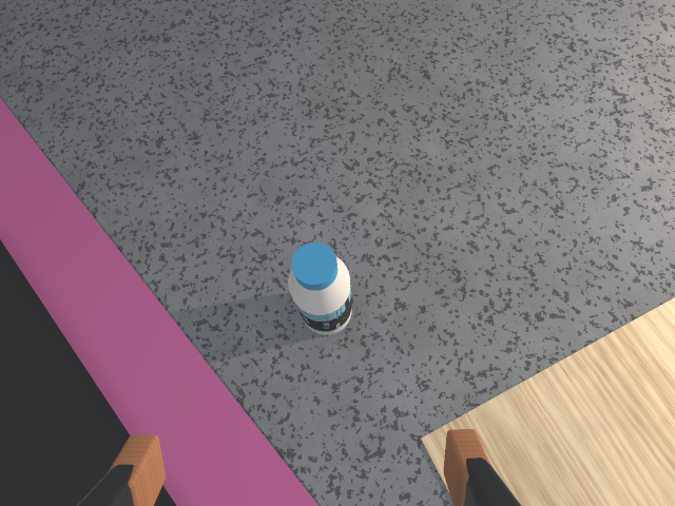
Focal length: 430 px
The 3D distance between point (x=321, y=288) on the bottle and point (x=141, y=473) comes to 17.5 cm.
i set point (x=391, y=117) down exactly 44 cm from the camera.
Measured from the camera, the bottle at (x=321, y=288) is 26.7 cm away.
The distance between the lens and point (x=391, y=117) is 44 cm.
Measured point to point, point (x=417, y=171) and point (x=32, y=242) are 106.7 cm apart.
